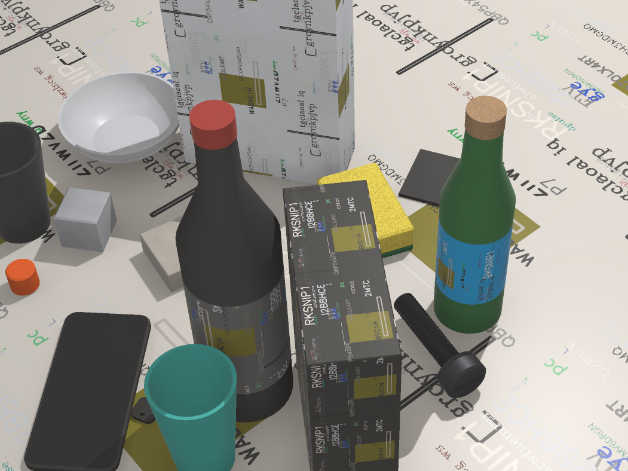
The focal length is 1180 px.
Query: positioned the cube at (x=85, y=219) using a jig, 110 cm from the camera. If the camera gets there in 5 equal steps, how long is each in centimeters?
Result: 22 cm
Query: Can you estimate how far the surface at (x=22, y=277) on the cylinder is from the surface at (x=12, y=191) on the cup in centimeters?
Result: 7.9 cm
